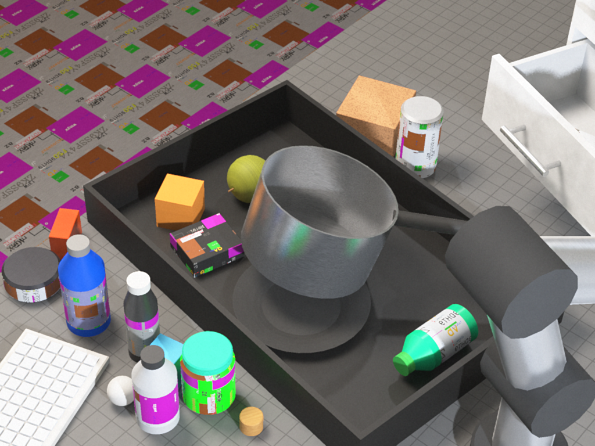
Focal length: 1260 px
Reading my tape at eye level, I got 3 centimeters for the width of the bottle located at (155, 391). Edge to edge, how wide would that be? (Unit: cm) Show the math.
Actual size = 3.0 cm (given)
Answer: 3.0 cm
